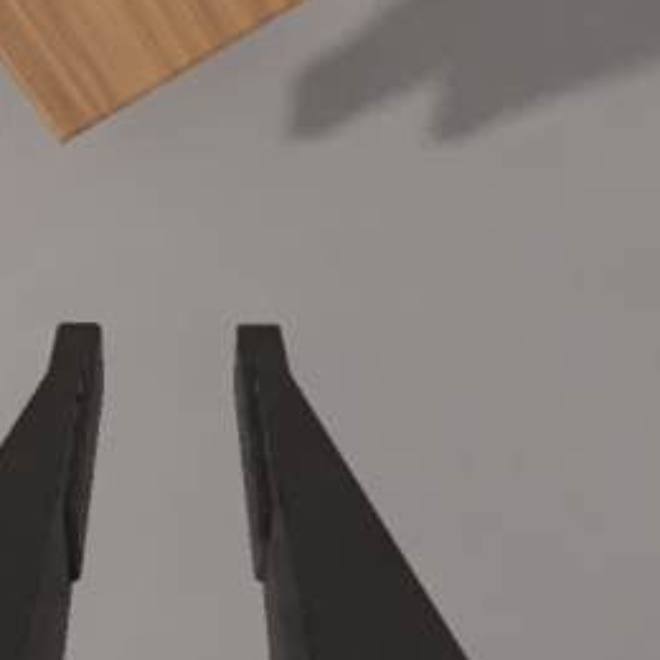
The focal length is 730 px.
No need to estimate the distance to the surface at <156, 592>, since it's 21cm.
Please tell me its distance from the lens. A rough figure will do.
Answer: 21cm
